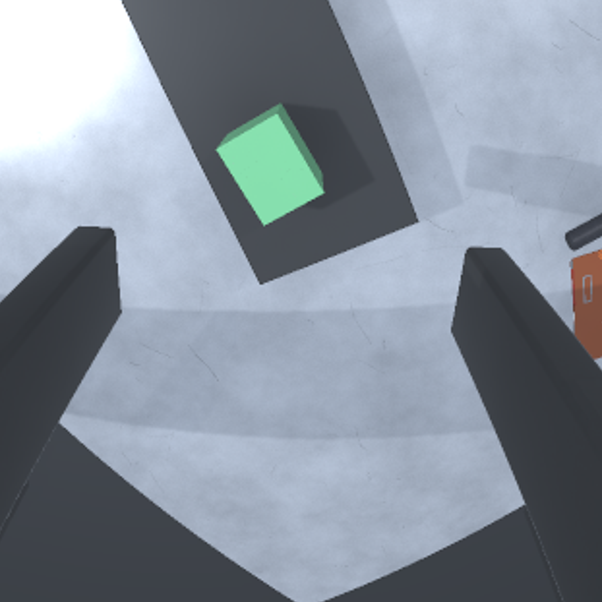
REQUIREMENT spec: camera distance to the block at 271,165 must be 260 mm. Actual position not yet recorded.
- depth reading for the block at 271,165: 217 mm
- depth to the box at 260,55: 228 mm
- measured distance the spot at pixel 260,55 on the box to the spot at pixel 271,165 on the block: 56 mm
